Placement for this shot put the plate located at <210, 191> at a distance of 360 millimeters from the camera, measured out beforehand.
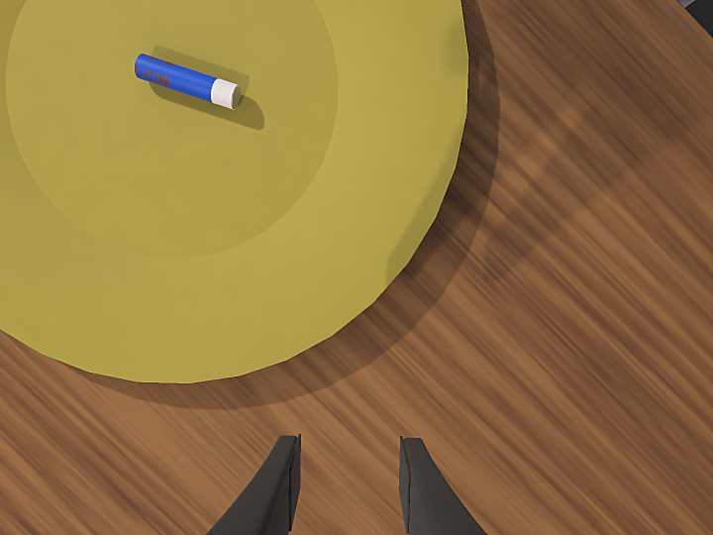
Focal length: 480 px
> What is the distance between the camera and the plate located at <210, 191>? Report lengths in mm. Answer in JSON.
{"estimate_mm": 360}
